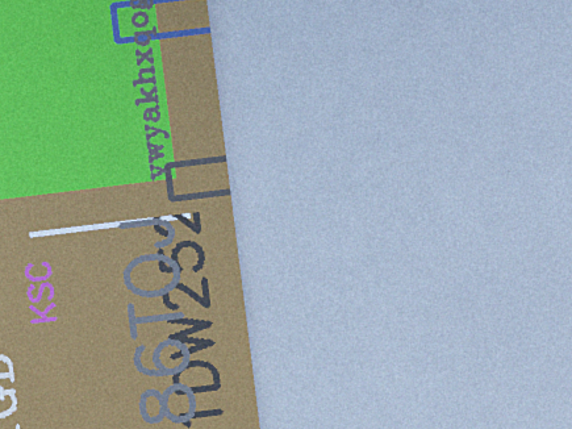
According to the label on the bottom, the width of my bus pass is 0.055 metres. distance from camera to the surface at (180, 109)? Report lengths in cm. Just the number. 89.2
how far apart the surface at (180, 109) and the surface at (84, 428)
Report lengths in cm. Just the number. 4
